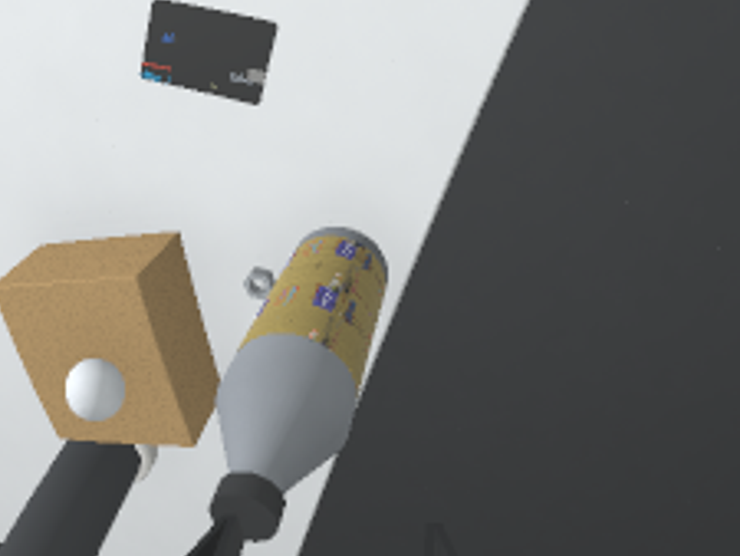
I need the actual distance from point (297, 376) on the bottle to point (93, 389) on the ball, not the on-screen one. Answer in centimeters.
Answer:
The vector from point (297, 376) on the bottle to point (93, 389) on the ball has a length of 17.9 centimeters.
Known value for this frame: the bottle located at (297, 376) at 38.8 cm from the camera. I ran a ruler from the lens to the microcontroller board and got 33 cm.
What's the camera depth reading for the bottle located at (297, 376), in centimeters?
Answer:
The camera is separated from the bottle located at (297, 376) by 38.8 centimeters.
